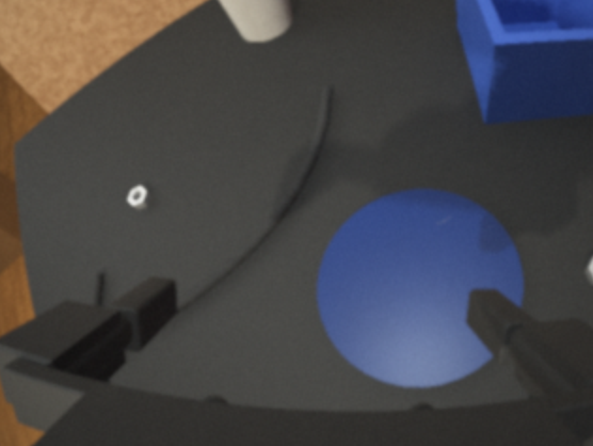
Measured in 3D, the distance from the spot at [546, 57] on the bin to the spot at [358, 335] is 167 mm.
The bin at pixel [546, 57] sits 171 mm from the camera.
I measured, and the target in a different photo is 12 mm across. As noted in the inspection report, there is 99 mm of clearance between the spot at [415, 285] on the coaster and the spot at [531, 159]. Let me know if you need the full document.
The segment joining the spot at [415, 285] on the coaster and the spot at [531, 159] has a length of 99 mm.
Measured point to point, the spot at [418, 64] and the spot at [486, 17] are 81 mm apart.
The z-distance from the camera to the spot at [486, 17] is 176 mm.
